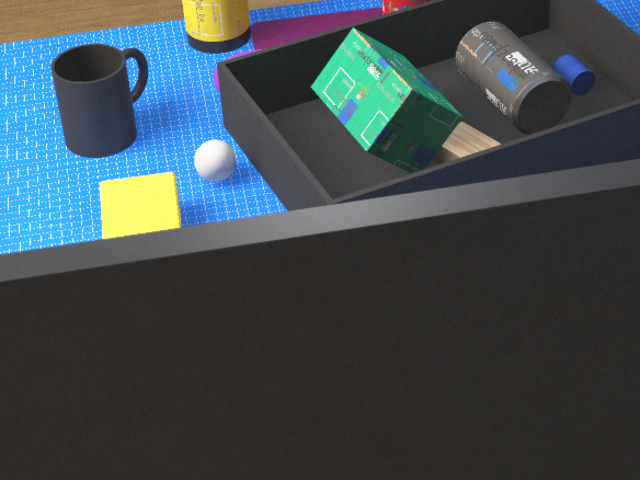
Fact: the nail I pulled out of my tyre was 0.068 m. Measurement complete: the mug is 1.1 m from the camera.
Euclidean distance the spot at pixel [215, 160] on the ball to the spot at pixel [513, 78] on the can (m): 0.2
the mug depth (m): 1.1
